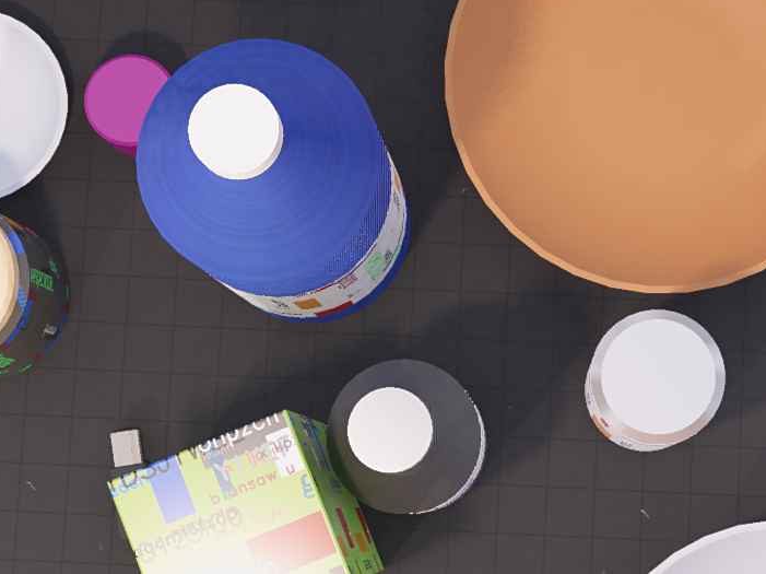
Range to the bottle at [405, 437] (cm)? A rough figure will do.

96

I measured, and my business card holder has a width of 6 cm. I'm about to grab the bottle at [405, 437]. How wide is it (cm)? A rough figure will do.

6

